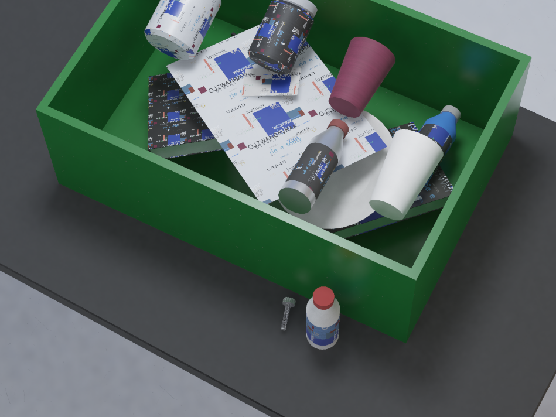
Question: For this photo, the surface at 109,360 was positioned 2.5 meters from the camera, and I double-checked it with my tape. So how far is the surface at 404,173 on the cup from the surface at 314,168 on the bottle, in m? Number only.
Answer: 0.1

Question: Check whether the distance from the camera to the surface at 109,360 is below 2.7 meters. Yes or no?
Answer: Yes.

